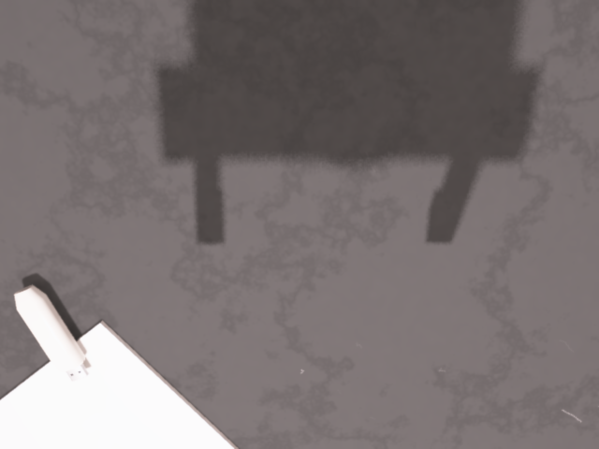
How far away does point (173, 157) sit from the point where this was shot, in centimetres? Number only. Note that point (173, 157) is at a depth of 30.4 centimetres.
30.4
